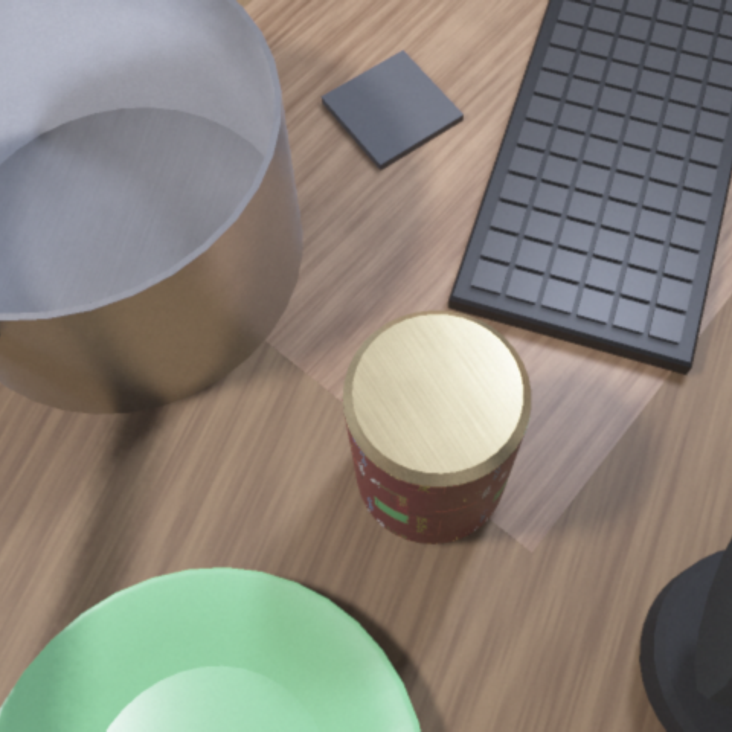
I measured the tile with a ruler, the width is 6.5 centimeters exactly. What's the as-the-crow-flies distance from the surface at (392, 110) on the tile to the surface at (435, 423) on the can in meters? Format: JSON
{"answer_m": 0.269}
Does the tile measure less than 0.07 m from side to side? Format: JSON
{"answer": true}
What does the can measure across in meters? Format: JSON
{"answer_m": 0.074}
